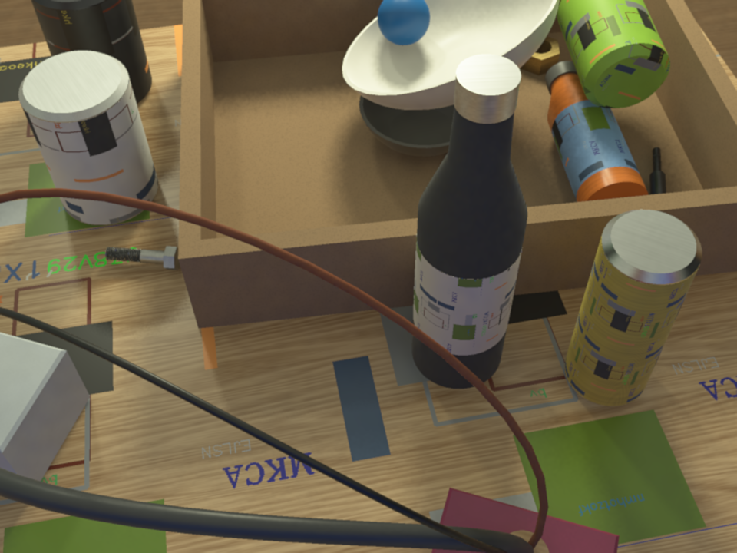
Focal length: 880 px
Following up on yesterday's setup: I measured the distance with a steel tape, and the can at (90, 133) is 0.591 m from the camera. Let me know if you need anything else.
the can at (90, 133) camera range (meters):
0.591
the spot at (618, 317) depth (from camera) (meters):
0.489
